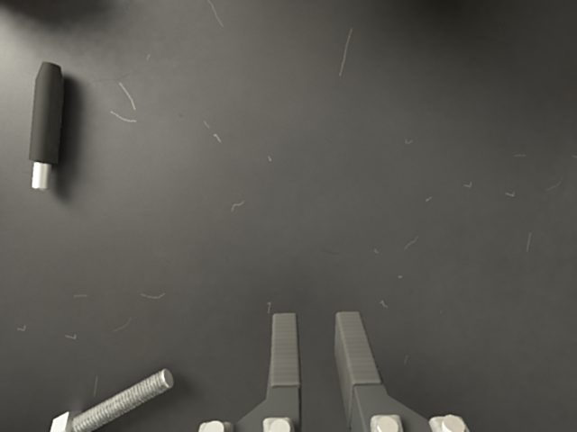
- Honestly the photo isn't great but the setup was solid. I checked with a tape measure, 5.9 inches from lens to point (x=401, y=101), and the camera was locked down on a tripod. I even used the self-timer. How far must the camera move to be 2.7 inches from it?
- 3.2 inches
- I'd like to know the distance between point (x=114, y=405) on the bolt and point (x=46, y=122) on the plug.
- ~4.4 inches
